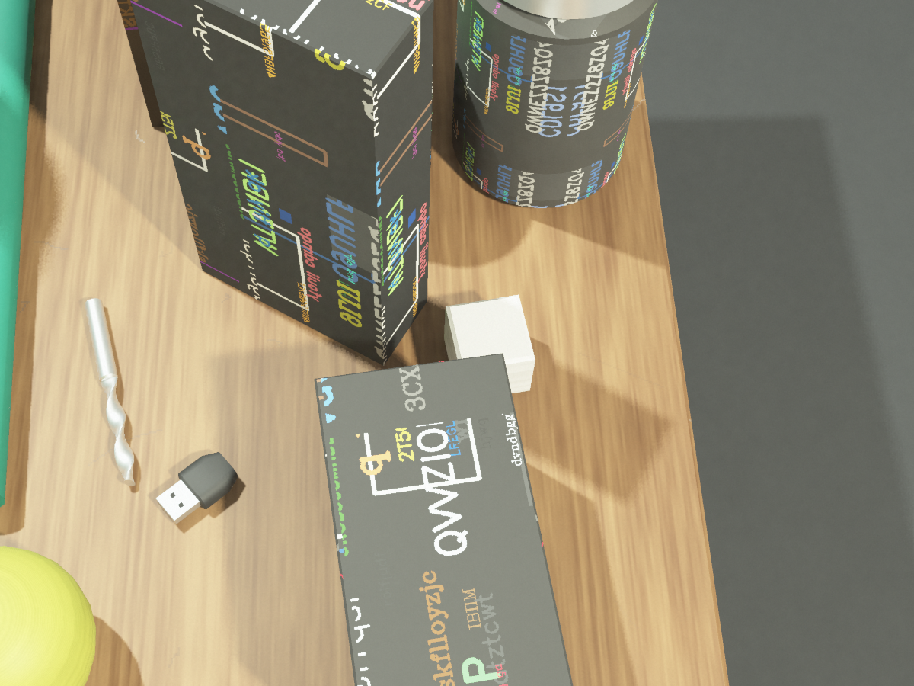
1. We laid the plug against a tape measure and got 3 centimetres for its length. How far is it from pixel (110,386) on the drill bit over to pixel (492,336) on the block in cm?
In the real scene, pixel (110,386) on the drill bit and pixel (492,336) on the block are separated by 15.5 centimetres, point to point.
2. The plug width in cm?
Measured across, the plug comes to 1.8 centimetres.
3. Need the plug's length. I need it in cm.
The span of the plug along its longest direction is 3 centimetres.
